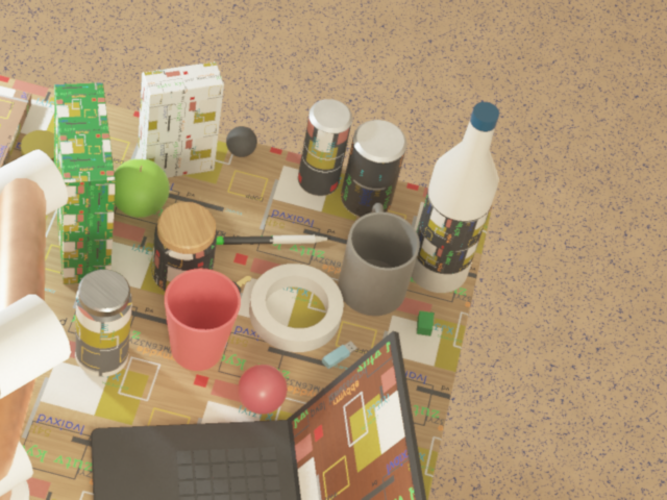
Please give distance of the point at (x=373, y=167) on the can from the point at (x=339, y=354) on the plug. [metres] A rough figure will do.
0.2 metres
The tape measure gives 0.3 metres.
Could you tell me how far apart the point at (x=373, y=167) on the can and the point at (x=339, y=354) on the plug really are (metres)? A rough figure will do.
0.3 metres
